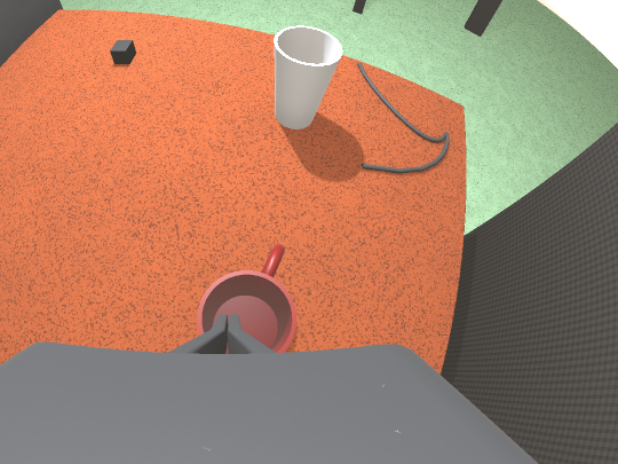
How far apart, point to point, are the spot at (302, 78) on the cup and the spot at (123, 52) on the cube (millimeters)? 281 mm
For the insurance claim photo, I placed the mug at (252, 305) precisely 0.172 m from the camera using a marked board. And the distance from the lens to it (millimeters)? 172 mm
